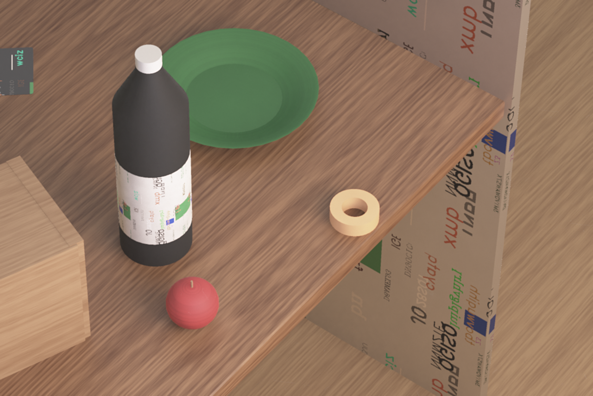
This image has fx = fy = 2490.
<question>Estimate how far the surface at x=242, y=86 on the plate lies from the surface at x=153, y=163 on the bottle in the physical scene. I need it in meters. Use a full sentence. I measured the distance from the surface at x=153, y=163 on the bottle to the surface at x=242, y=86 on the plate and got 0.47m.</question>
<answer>The distance from the surface at x=153, y=163 on the bottle to the surface at x=242, y=86 on the plate is 0.47 m.</answer>
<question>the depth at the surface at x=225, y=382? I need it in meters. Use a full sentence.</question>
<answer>The surface at x=225, y=382 sits 3.71 m from the camera.</answer>
